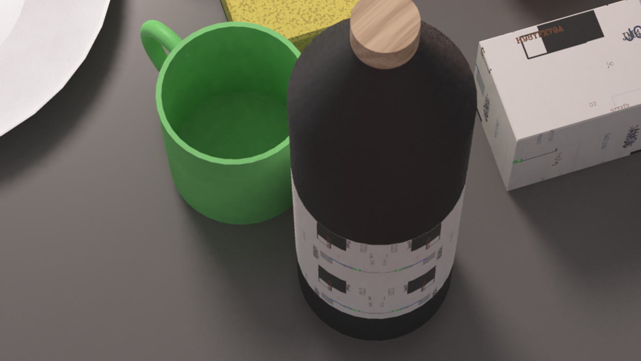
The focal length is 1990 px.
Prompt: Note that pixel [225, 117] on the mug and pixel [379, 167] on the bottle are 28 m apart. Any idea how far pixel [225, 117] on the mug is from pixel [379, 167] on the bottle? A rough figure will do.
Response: Roughly 28 centimetres. The 28 m figure must have the wrong number or unit.

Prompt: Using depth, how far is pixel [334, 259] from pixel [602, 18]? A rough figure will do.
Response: 22 centimetres

